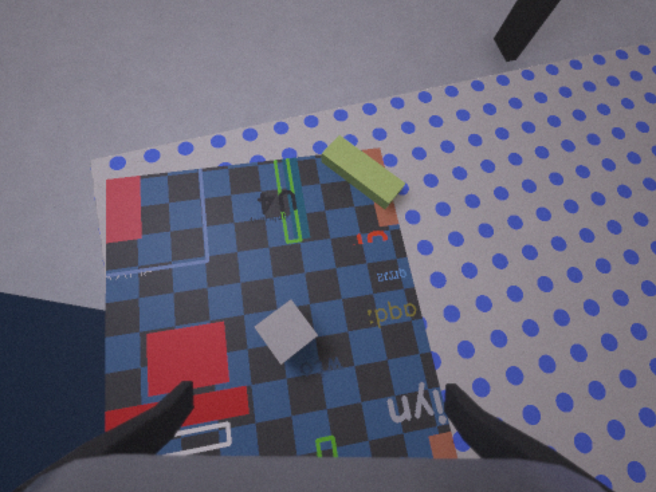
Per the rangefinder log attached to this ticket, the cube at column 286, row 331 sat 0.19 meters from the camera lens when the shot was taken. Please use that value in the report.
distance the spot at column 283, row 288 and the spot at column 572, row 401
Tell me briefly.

Straight line: 0.231 meters.

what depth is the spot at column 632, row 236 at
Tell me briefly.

Depth: 0.269 meters.

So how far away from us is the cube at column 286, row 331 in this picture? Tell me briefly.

Using the given value, 0.19 meters.

